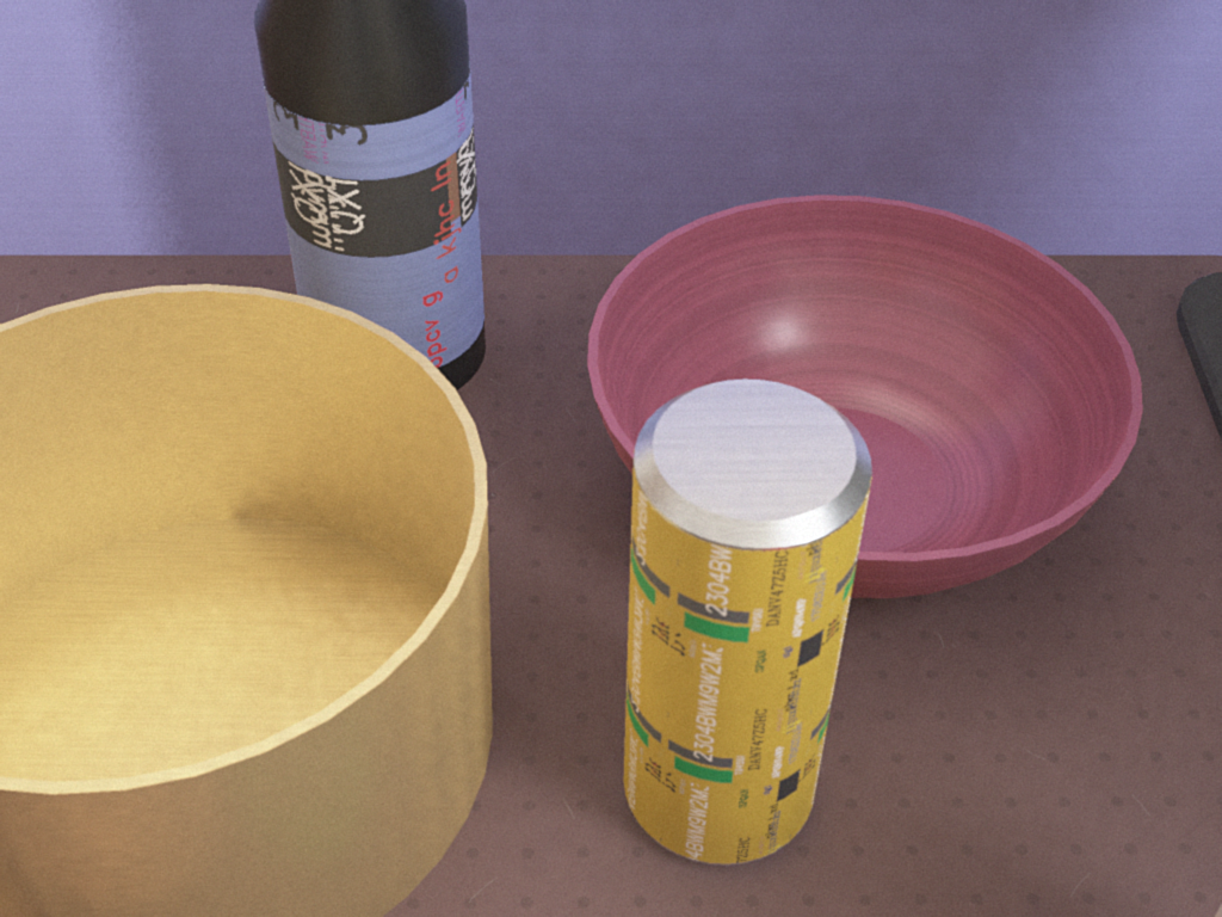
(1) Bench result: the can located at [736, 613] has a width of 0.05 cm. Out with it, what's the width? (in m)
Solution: Roughly 0.05 m. The 0.05 cm figure must have the wrong number or unit.
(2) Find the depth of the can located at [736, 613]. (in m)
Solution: 0.351 m
